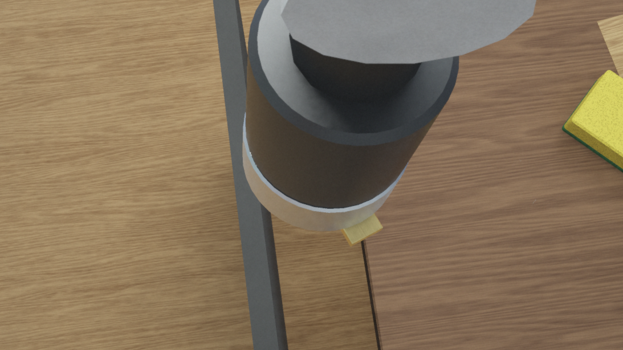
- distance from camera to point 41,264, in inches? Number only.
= 54.7
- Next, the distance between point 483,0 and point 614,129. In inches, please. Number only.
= 25.1
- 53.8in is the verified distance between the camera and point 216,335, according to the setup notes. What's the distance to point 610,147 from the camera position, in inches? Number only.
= 28.9
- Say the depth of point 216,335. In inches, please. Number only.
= 53.8
